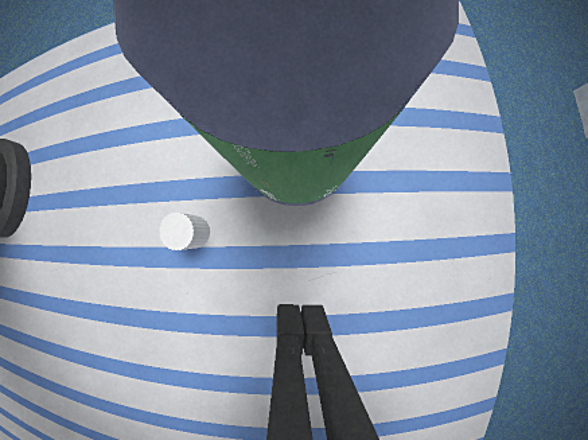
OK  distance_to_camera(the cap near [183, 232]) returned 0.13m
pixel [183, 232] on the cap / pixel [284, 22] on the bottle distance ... 0.12m
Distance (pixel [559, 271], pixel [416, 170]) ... 1.46m
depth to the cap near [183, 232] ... 0.13m
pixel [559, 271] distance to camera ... 0.95m
